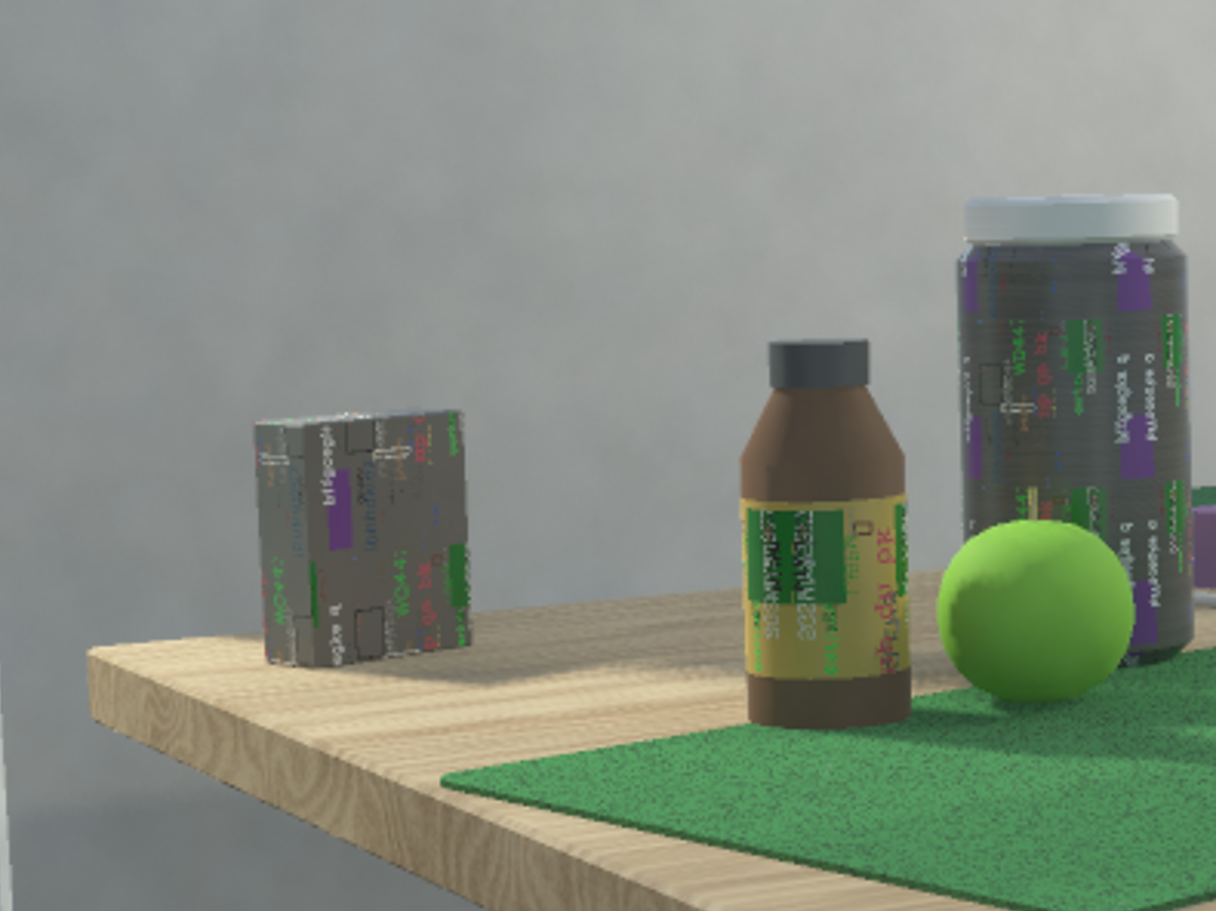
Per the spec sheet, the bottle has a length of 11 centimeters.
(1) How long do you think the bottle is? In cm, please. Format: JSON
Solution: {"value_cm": 11}
